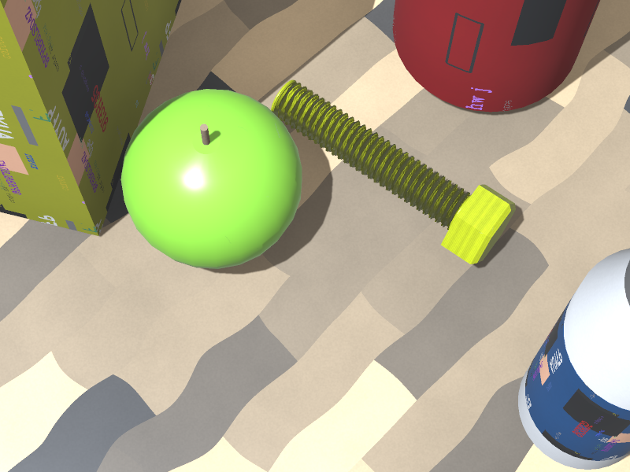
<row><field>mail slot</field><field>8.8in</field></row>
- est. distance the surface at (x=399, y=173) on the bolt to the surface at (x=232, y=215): 2.7in.
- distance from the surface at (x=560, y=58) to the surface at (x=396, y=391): 5.2in.
